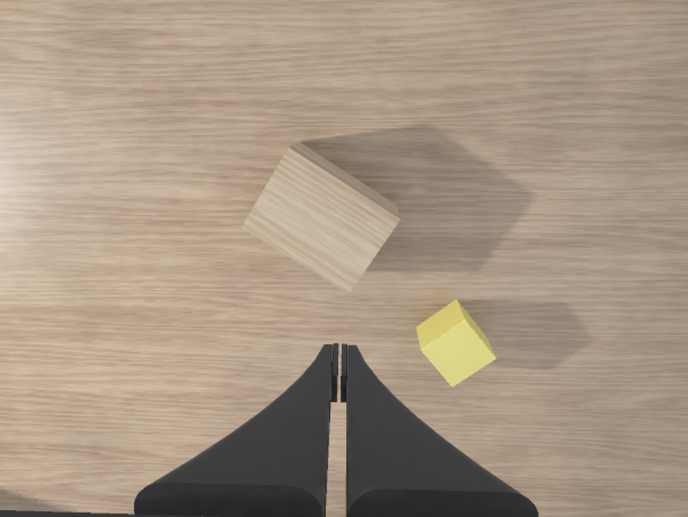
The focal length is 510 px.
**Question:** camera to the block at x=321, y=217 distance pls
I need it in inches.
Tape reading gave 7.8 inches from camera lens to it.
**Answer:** 7.8 inches

